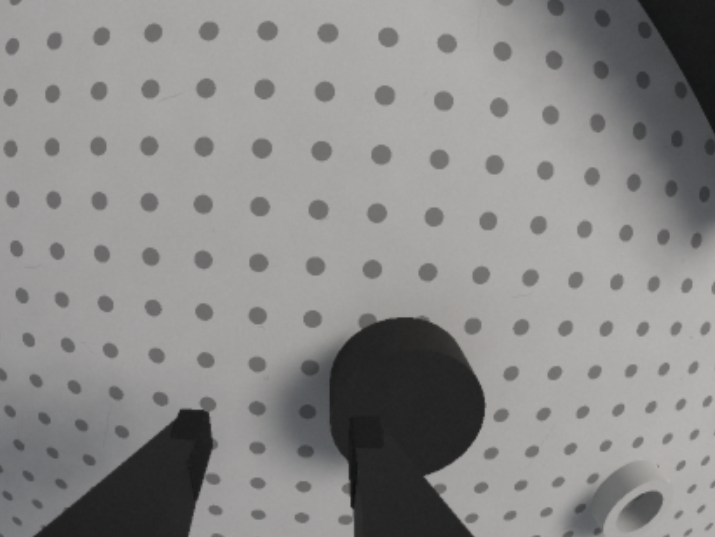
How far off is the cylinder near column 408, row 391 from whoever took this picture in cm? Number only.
18
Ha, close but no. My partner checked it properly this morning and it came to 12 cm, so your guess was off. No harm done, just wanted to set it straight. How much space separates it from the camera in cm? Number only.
12
